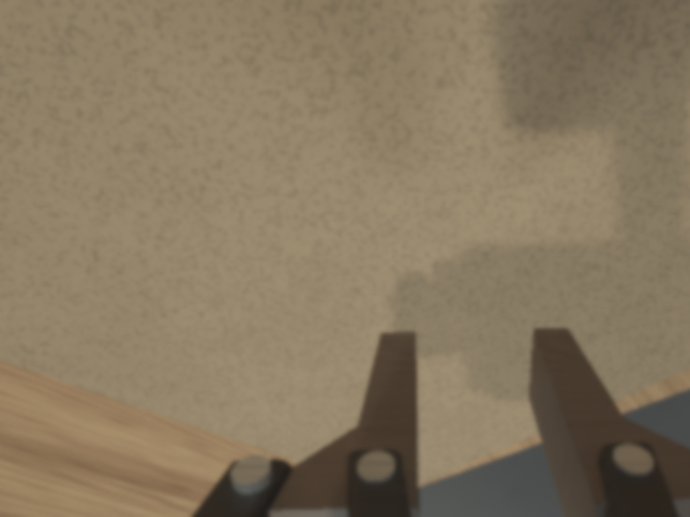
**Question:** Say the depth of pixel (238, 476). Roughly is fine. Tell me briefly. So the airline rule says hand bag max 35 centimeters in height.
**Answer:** Pixel (238, 476) sits about 7 centimeters away.

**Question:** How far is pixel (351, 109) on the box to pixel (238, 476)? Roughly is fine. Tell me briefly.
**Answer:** My estimate is 7 centimeters.

